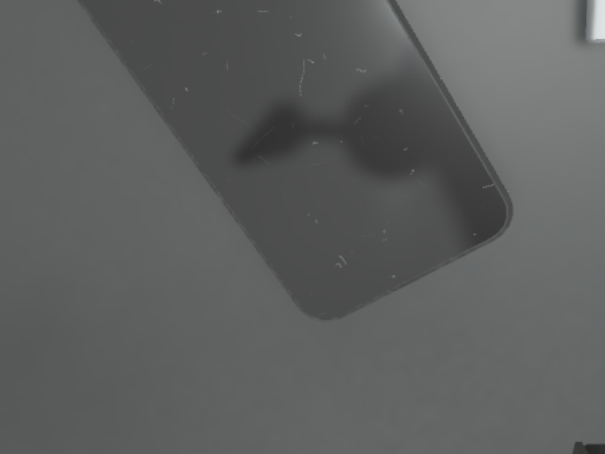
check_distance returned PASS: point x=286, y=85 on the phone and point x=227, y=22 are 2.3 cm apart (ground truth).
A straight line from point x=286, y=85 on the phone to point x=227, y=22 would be 2.3 cm long.
